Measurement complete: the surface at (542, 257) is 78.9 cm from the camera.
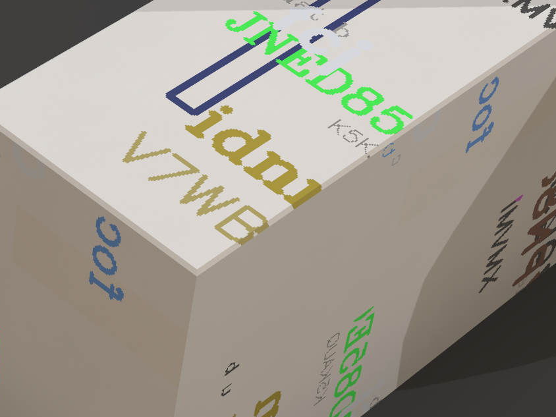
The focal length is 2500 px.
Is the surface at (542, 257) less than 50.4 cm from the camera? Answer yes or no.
No.

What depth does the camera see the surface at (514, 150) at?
The camera is 72 cm from the surface at (514, 150).

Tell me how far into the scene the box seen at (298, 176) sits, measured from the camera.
Depth: 63.4 cm.

